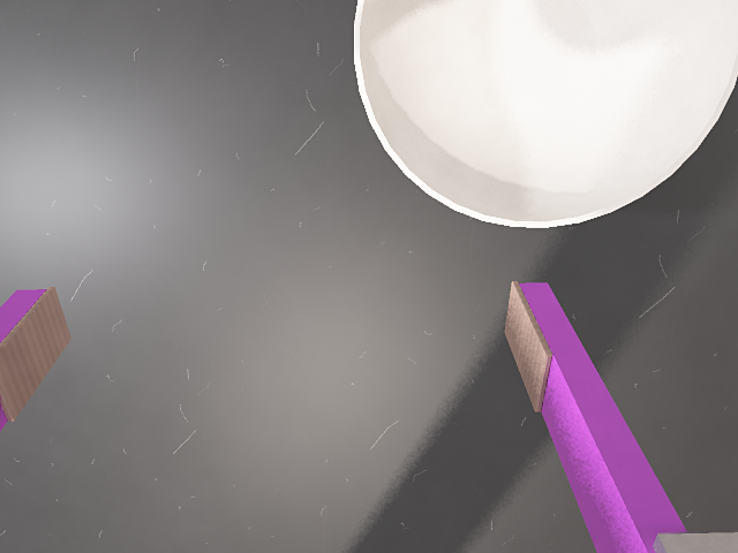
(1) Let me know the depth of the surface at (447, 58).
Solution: ~33.1 centimetres
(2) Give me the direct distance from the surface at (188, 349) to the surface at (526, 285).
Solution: ~31.5 centimetres
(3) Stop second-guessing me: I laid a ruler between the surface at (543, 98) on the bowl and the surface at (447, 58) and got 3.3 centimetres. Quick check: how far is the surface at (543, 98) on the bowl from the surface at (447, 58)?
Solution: 3.3 centimetres
